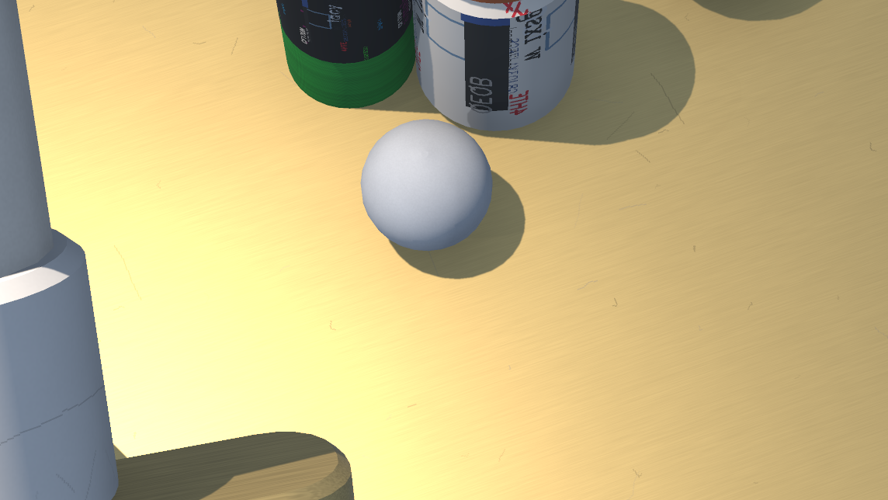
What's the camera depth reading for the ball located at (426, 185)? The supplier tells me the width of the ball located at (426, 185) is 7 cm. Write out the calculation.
Actual span ~ 7.0 cm (as stated)
Edges: (361, 184), (491, 184)
Apparent span = 491 - 361 = 130 px
Focal length ~ 2010 px
Depth = focal length * actual span / apparent span = 2010 * 7.0 / 130 = 108.2 cm
